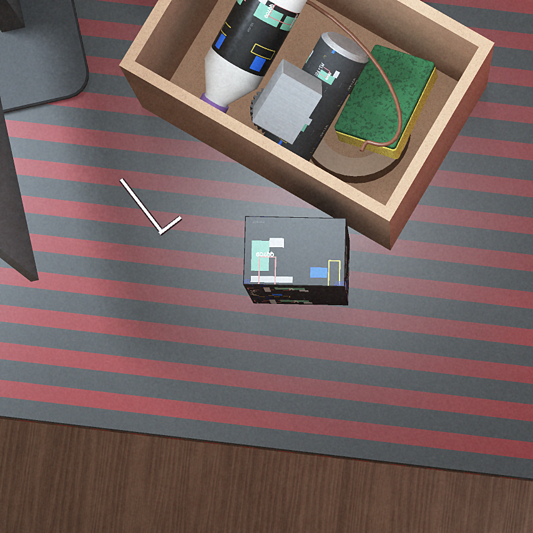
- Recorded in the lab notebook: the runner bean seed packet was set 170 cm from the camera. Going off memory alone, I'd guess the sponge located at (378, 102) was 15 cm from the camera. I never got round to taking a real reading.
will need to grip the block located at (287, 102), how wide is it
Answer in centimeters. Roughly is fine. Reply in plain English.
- In reality, the block located at (287, 102) is 5 cm wide.
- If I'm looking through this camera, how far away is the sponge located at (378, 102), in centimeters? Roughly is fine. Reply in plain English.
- The sponge located at (378, 102) is at a depth of 253 cm.
